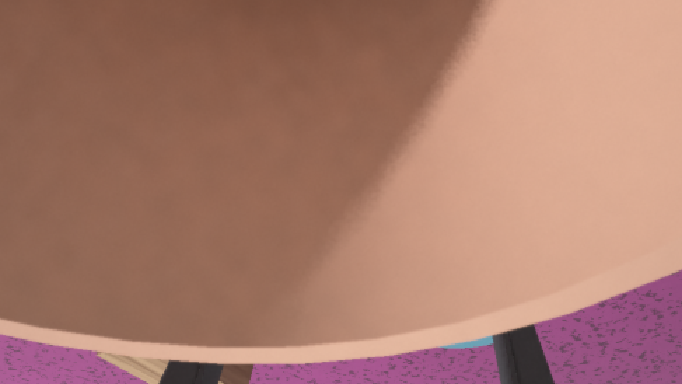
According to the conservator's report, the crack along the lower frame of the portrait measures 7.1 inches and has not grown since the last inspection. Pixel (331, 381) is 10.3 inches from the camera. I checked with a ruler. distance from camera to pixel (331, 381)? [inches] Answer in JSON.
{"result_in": 10.3}

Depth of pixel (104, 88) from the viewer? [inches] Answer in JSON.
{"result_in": 2.1}

